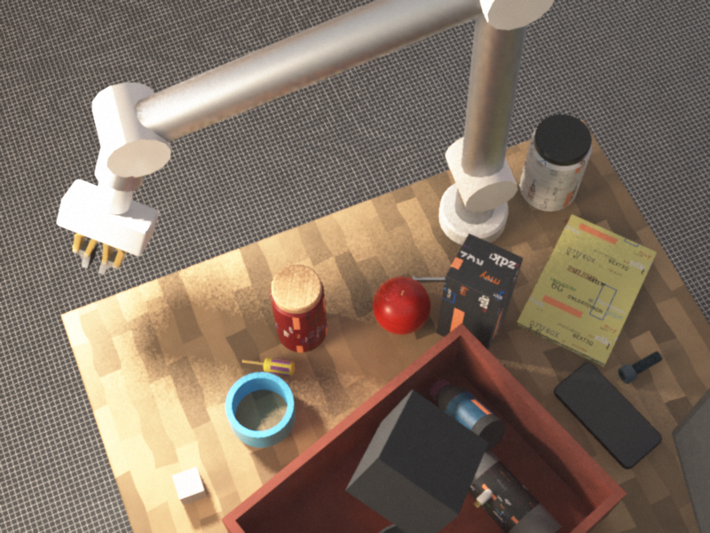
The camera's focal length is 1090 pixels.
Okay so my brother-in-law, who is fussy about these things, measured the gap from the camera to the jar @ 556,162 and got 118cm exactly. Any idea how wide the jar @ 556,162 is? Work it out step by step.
Depth ≈ 118.0 cm (as stated)
Endpoints: (527, 155), (584, 170)
Size in pixels = √((584 - 527)² + (170 - 155)²) = 59 px
True size = depth · size in pixels / focal length = 118.0 · 59 / 1090 = 6.4 cm
